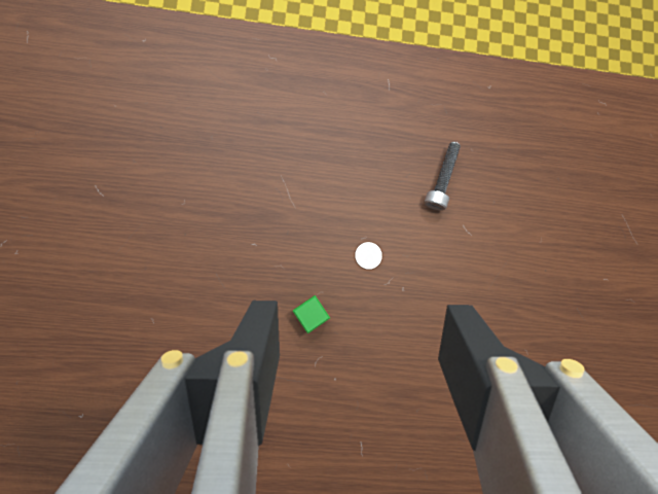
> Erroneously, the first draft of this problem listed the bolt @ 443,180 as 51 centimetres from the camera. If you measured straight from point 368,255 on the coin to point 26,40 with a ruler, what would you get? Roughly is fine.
Close to 40 centimetres.
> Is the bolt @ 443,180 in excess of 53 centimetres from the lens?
nope
